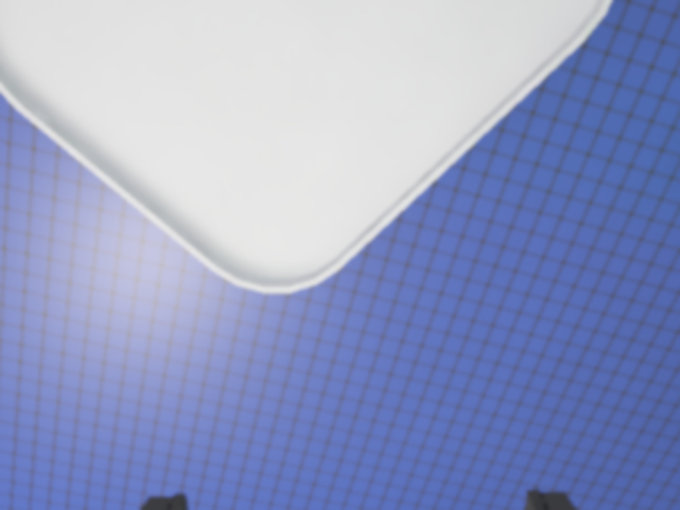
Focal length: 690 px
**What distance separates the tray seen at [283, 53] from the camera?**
Approx. 28.8 cm

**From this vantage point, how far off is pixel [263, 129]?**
Approx. 30 cm

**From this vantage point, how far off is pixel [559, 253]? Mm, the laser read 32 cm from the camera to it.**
32 cm

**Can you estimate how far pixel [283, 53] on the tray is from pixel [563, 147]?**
Approx. 12.6 cm

